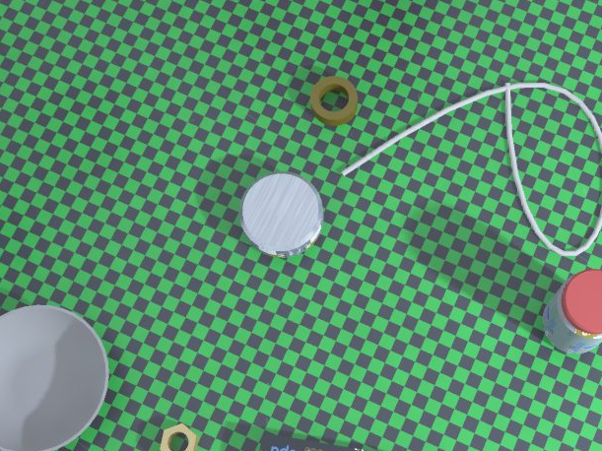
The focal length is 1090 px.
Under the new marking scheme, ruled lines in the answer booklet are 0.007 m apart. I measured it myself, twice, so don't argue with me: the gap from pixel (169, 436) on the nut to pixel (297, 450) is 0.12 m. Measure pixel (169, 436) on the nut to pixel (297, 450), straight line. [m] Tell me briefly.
The straight-line distance between pixel (169, 436) on the nut and pixel (297, 450) is 0.12 m.
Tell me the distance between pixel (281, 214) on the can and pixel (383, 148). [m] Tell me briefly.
Between pixel (281, 214) on the can and pixel (383, 148), the distance is 0.13 m.
